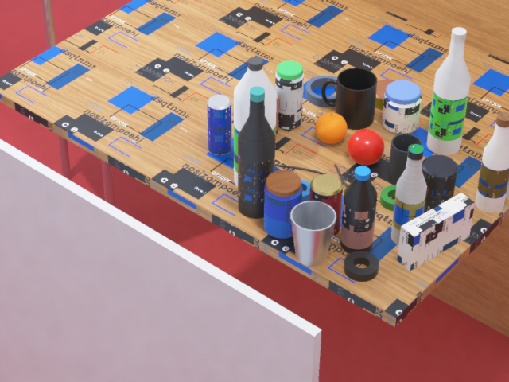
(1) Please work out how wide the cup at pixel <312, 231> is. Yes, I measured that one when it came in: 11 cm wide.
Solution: 11 cm
